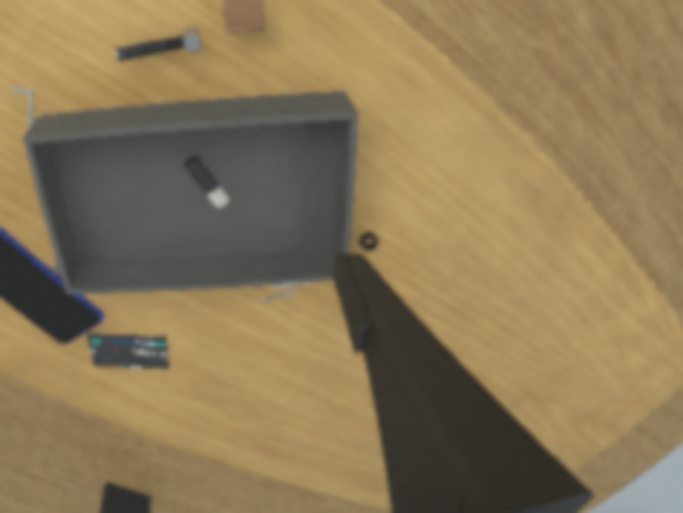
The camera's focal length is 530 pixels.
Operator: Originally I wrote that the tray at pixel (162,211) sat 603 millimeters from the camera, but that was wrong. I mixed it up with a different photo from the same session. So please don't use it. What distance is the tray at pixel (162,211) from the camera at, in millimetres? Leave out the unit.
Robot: 429
